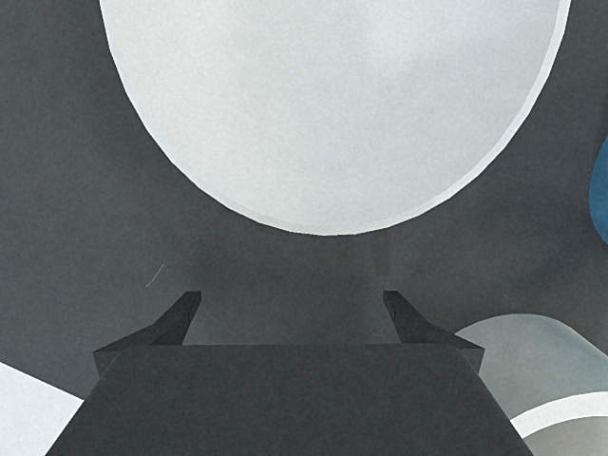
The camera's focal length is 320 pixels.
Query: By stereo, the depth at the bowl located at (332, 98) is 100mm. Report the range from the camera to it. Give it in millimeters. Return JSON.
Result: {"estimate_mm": 100}
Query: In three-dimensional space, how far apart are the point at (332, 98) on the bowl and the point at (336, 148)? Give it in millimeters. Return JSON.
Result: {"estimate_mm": 16}
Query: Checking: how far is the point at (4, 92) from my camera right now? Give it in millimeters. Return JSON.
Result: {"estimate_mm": 100}
